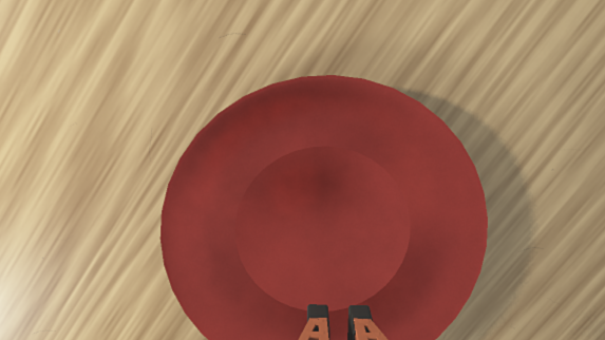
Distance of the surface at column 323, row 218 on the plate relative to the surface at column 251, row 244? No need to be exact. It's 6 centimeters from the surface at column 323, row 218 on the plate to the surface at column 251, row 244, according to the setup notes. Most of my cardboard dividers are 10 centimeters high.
6 centimeters
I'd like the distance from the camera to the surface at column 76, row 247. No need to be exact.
Around 32 centimeters
